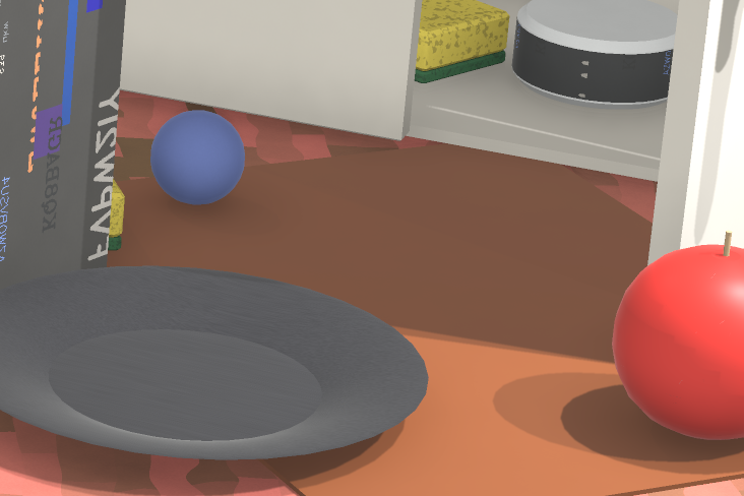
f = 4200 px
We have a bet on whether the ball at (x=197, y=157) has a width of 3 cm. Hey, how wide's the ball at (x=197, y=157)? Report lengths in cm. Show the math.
Depth ≈ 188.6 cm
Edges: (150, 157), (244, 157)
Size in the image = 244 - 150 = 94 px
True size = depth × size in the image / focal length = 188.6 × 94 / 4200 = 4.2 cm
